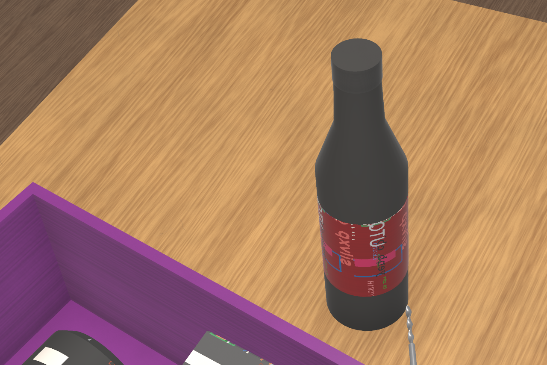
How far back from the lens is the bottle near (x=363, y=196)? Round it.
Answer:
69 centimetres
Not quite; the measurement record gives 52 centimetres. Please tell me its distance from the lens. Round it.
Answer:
52 centimetres
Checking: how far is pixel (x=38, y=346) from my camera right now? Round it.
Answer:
61 centimetres
